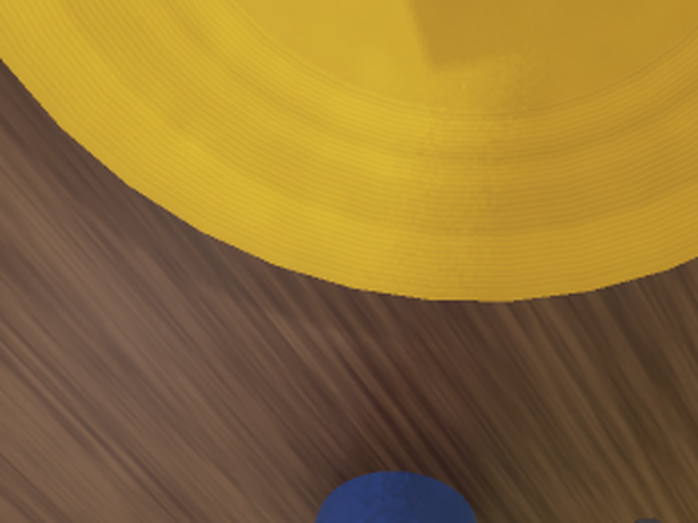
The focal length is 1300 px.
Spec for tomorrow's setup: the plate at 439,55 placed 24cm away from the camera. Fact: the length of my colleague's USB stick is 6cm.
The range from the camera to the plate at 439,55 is 35.5cm.
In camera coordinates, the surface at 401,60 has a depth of 35.7cm.
